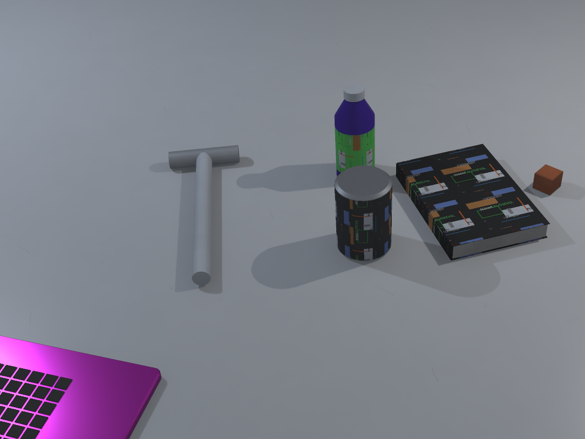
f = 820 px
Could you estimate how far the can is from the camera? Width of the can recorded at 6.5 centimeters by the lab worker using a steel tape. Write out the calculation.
True size ≈ 6.5 cm (from the question)
Edges: (335, 213), (391, 213)
Size in the image = 391 − 335 = 56 px
Distance from the camera = focal length × true size / size in the image = 820 × 6.5 / 56 = 95.2 cm
